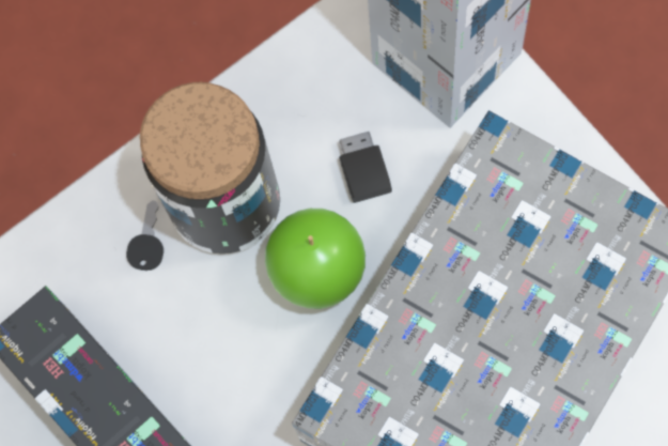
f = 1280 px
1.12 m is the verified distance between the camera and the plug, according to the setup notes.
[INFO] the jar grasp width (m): 0.09
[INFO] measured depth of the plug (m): 1.12
